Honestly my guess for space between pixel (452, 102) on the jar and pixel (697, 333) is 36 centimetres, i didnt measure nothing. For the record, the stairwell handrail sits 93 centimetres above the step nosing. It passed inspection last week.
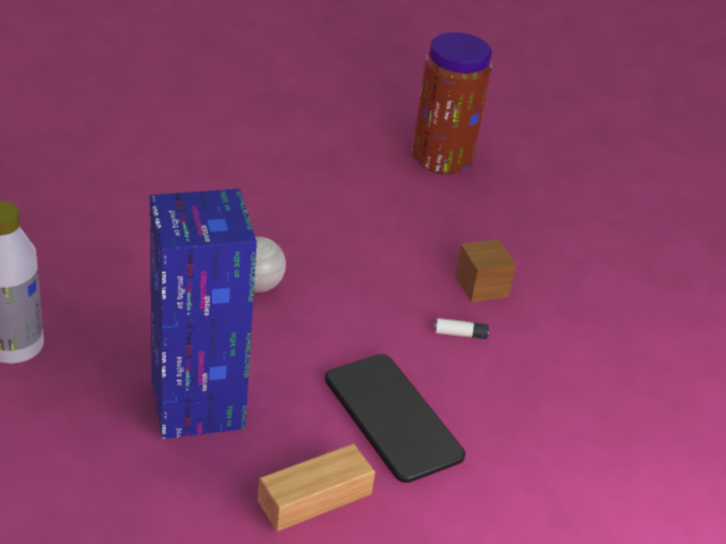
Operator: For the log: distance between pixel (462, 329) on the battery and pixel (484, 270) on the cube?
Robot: 6.7 centimetres
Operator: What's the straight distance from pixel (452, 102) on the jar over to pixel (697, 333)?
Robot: 35.5 centimetres
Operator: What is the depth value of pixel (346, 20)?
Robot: 162.9 centimetres
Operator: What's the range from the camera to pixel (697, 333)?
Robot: 119.9 centimetres
